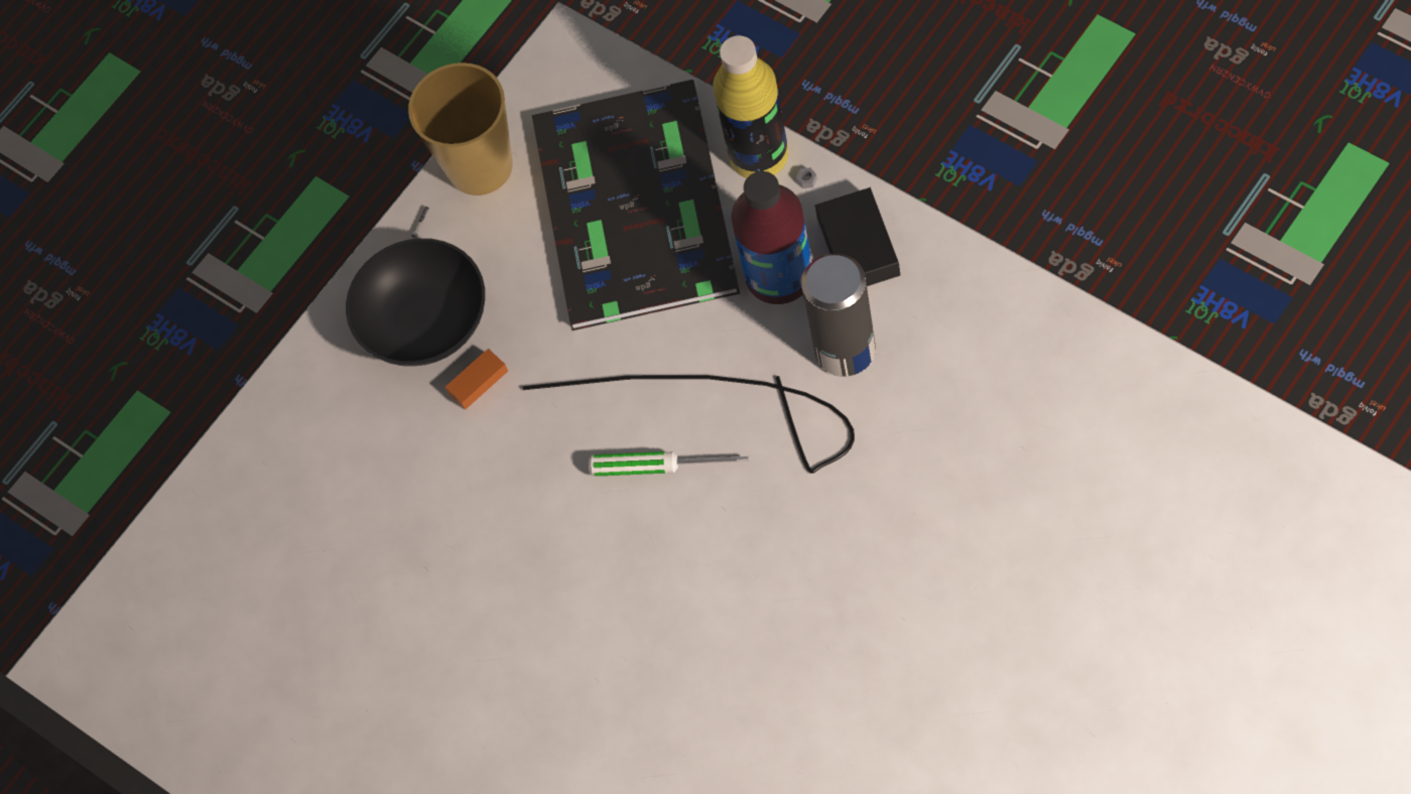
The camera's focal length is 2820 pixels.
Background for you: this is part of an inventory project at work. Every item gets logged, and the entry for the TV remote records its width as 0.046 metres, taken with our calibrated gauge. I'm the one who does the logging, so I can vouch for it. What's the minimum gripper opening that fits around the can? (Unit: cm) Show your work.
Depth ~ 234.1 cm
Edges: (808, 320), (870, 309)
Size in the image = sqrt((870 - 808)**2 + (320 - 309)**2) = 63 px
True size = depth * size in the image / focal length = 234.1 * 63 / 2820 = 5.2 cm
